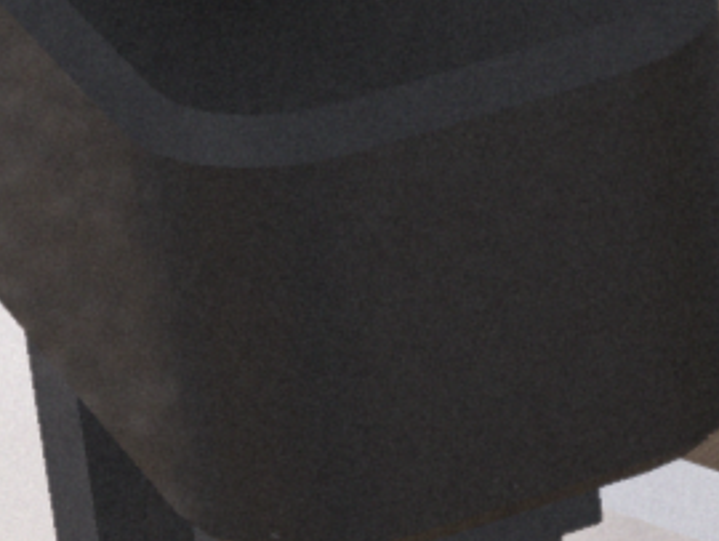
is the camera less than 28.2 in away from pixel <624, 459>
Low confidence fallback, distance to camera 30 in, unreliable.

Yes

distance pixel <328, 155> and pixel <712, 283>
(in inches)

1.8

